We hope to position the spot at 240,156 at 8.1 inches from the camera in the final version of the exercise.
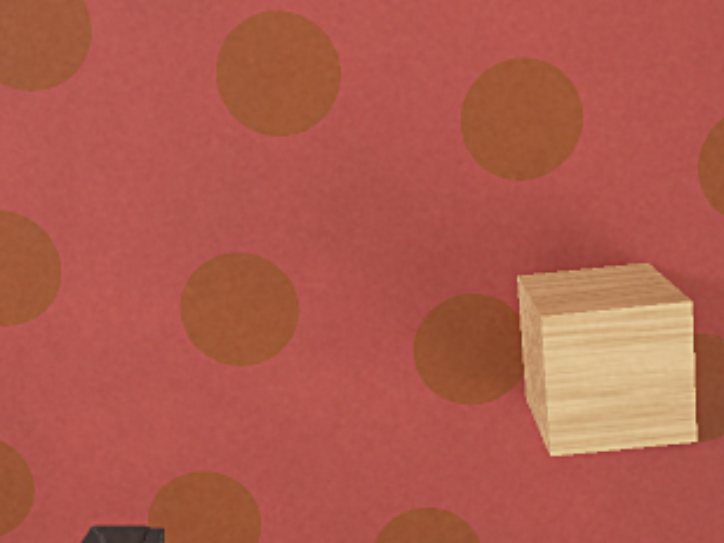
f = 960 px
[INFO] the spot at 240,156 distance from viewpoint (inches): 7.8
